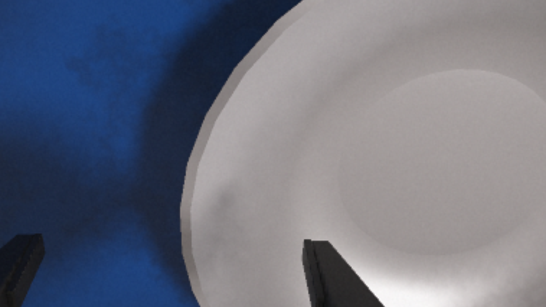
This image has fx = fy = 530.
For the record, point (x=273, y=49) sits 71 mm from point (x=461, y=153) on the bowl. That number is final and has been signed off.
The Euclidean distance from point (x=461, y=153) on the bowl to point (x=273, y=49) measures 71 mm.
